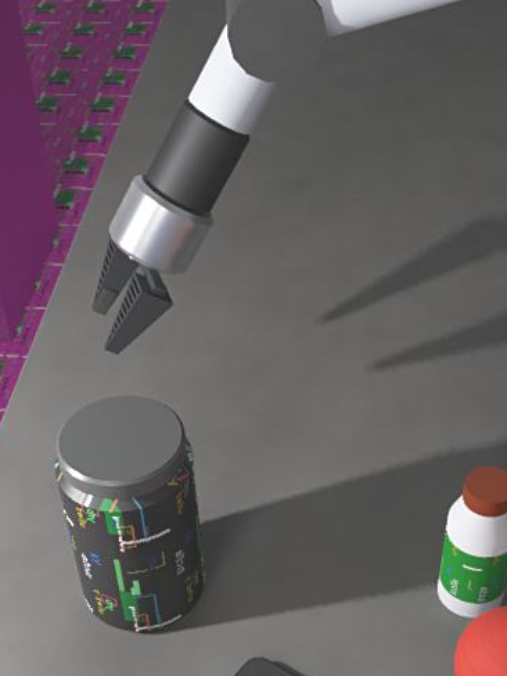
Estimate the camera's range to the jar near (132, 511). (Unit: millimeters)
600

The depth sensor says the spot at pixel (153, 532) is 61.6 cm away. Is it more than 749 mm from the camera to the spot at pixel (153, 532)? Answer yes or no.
No.

